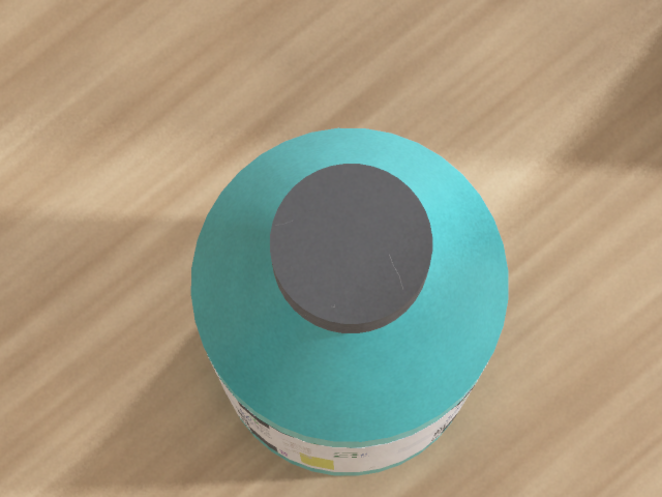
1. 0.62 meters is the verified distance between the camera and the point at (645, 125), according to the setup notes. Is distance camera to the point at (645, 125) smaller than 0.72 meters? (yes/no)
Yes.
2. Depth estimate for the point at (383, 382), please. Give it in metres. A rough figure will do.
The depth is 0.47 meters.
